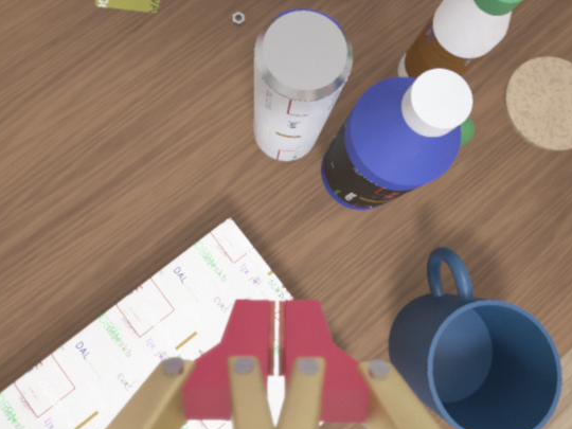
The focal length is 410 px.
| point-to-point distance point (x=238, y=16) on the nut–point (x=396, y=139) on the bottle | 21.5 centimeters. |
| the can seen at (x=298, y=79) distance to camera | 21.3 centimeters. |
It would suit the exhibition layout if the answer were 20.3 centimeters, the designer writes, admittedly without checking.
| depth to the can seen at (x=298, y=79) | 21.3 centimeters. |
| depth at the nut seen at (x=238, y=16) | 35.5 centimeters. |
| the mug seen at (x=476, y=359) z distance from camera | 33.3 centimeters. |
